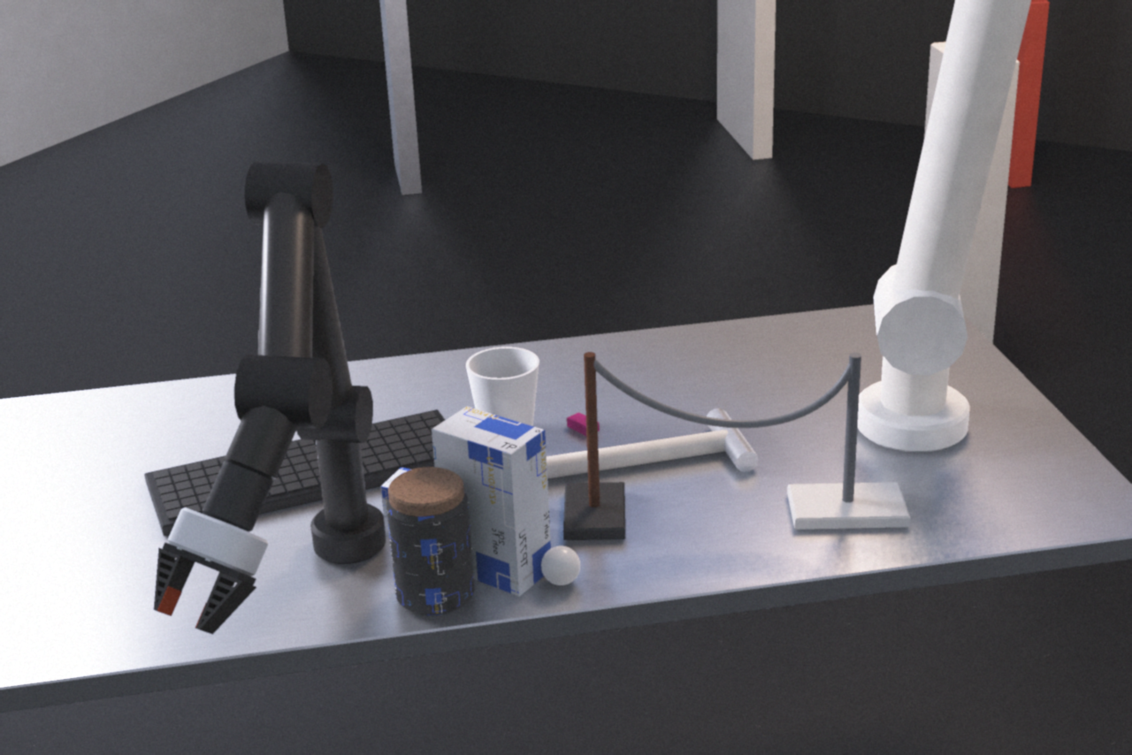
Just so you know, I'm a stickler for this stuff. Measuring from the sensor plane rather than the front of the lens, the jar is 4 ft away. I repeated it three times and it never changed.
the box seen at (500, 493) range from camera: 4 ft
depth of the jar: 4 ft
